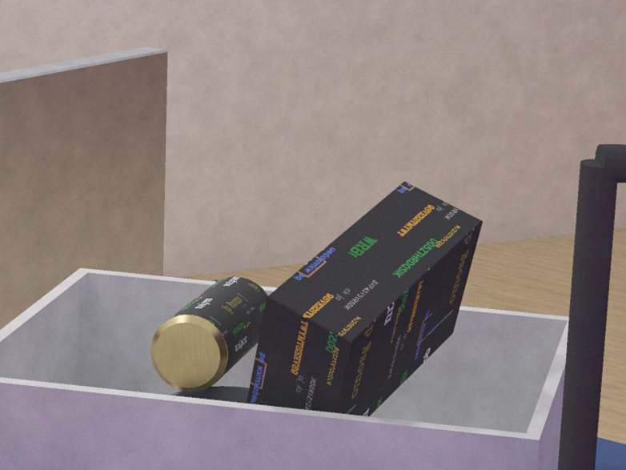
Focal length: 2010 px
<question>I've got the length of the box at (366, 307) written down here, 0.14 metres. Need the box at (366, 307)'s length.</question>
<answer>0.14 metres</answer>
